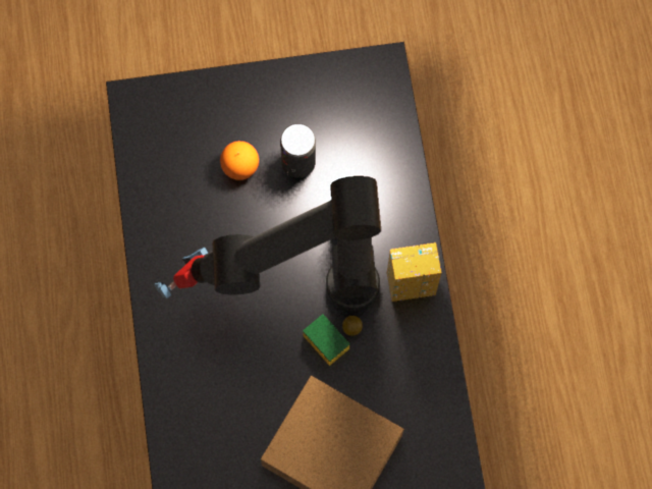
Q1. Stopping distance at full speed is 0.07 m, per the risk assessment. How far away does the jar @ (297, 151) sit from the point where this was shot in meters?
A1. 3.2 m.

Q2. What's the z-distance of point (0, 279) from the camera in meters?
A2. 3.92 m.

